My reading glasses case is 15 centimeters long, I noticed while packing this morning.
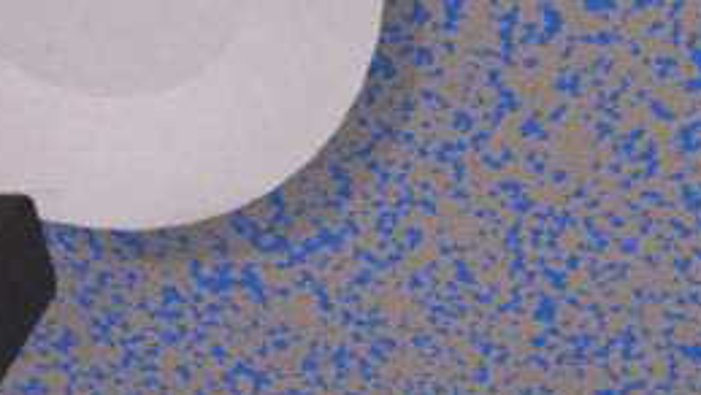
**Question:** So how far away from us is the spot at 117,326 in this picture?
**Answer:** Roughly 27.1 centimeters.

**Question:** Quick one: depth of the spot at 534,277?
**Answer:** Roughly 24.3 centimeters.

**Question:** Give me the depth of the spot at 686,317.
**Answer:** Roughly 24.3 centimeters.

